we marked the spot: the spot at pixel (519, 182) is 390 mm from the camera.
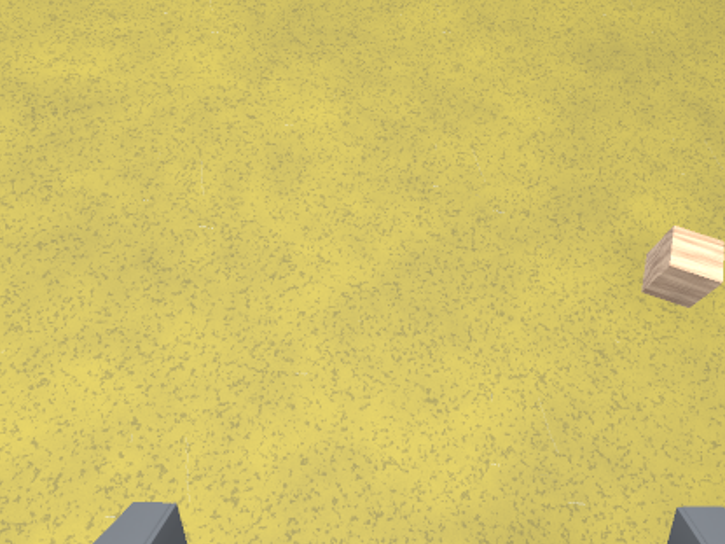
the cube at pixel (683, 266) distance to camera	305 mm
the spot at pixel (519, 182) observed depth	390 mm
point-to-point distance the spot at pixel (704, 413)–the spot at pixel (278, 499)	276 mm
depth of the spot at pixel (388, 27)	490 mm
